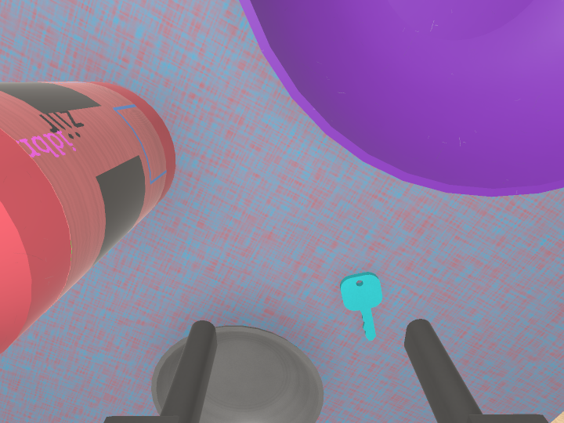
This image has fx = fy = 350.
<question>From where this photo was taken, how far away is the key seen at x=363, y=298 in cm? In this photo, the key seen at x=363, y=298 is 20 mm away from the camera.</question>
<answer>20 mm can't be right. It looks like about 20.1 centimetres.</answer>
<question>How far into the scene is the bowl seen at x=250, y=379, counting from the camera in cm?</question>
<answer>22.3 centimetres</answer>
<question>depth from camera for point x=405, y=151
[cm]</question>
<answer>13.3 centimetres</answer>
